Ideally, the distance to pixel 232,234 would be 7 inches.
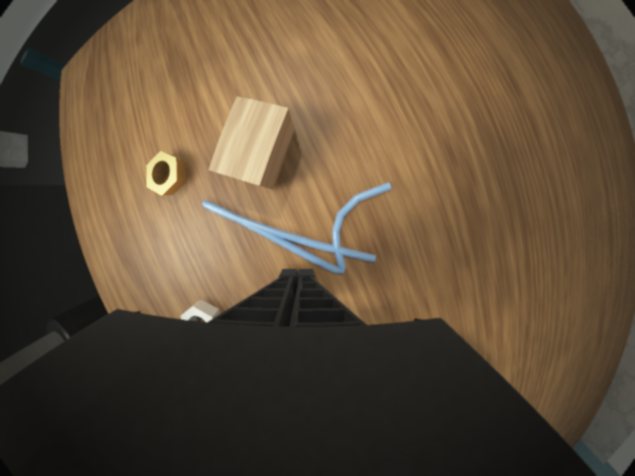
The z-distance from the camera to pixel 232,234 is 6 inches.
